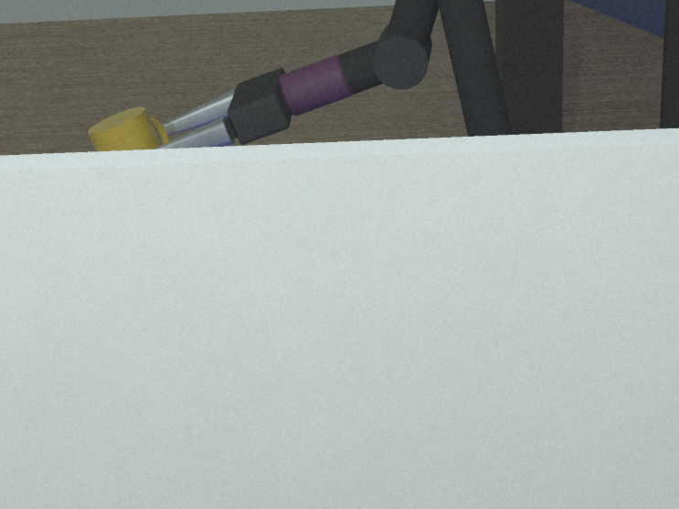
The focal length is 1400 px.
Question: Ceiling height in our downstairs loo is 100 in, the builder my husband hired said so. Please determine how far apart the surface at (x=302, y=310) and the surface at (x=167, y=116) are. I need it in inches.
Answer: approximately 159.8 in

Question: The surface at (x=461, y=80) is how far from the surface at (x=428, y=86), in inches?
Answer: approximately 128.7 in

